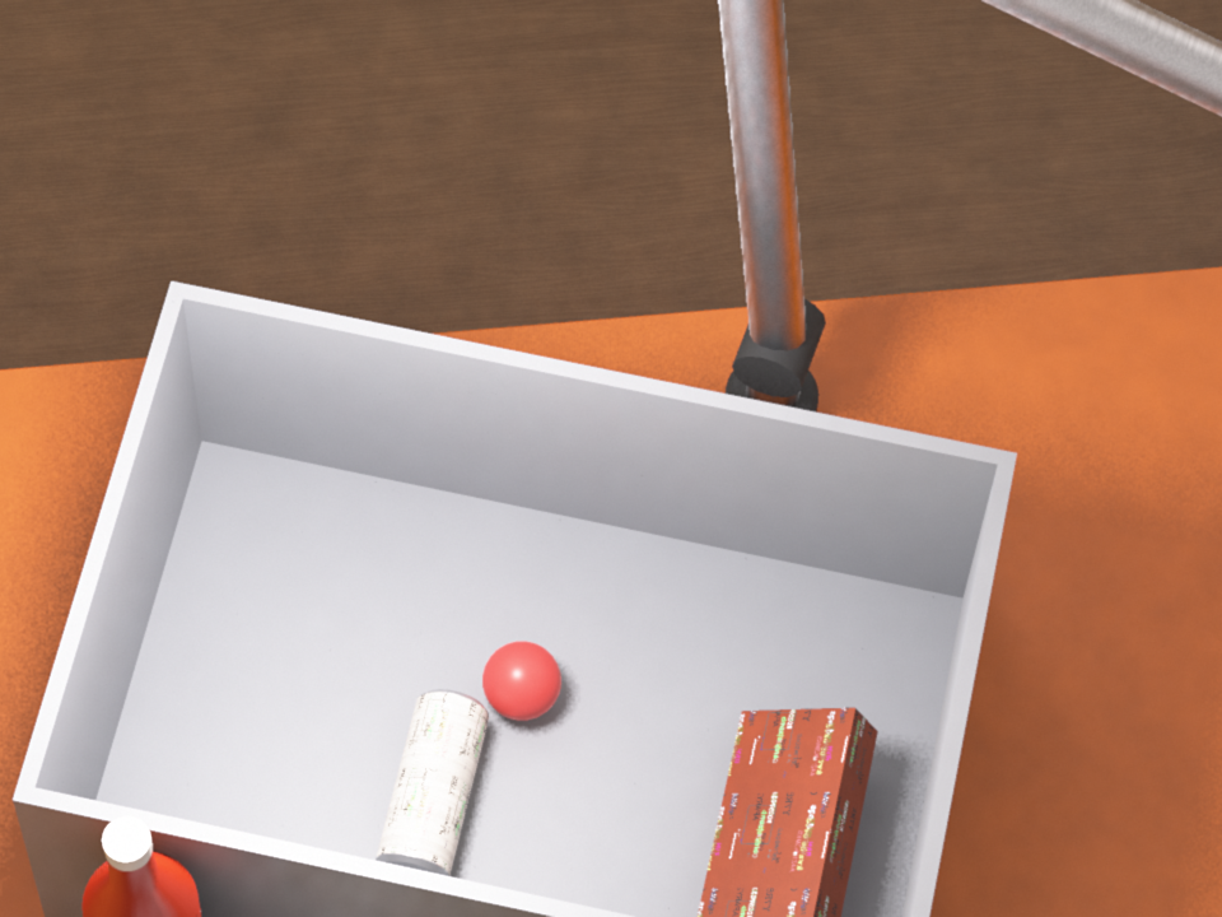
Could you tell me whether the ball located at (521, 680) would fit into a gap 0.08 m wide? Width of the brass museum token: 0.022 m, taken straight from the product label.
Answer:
Yes
